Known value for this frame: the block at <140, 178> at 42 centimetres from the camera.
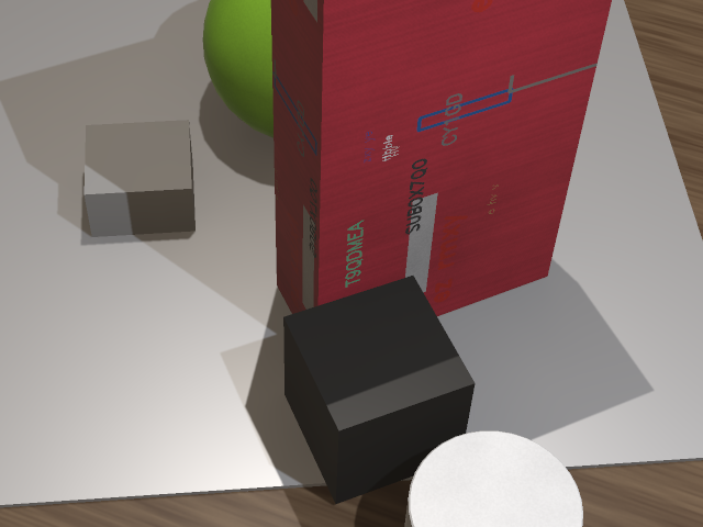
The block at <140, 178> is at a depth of 42 centimetres.
